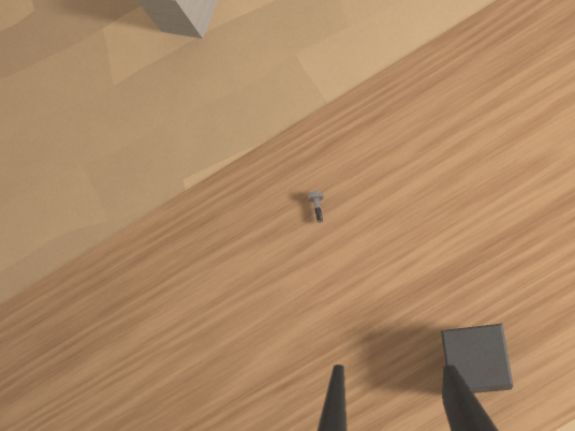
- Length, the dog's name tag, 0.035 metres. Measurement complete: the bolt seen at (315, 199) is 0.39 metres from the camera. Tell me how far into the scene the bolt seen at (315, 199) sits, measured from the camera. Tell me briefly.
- 0.39 metres from the camera.
